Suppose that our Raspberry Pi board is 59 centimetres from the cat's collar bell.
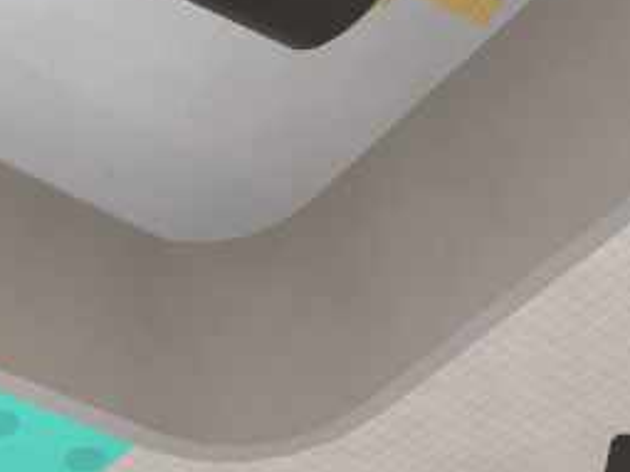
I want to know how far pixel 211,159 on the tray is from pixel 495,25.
roughly 4.7 centimetres
